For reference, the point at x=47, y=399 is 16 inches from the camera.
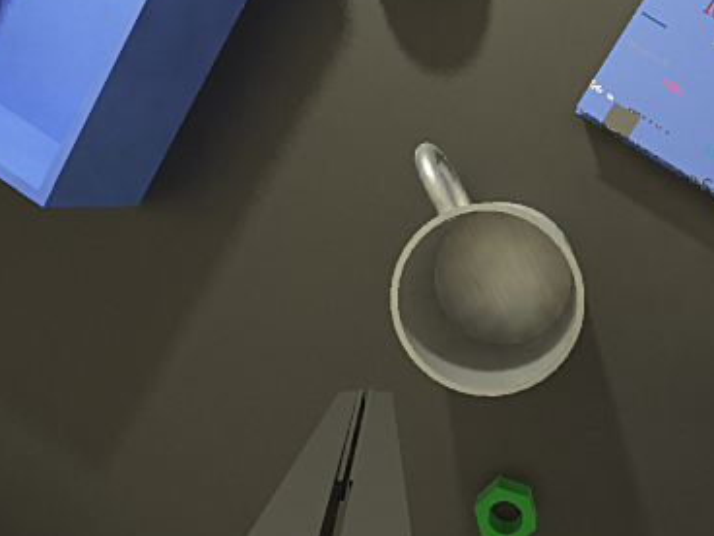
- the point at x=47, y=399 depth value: 16 inches
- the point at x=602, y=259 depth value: 12 inches
